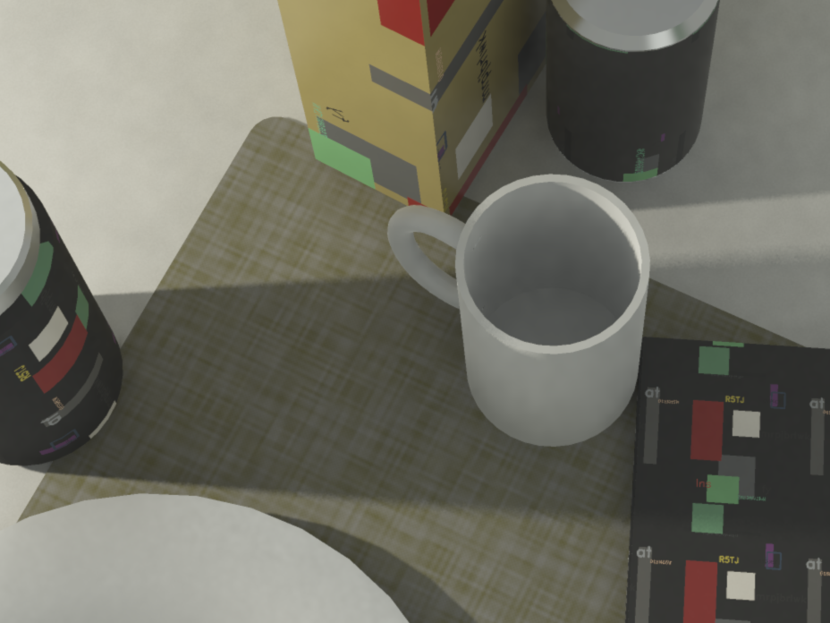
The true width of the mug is 7.7 centimetres.
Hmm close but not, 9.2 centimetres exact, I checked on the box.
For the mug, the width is 9.2 centimetres.
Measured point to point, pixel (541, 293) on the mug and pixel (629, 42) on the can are 15.5 centimetres apart.
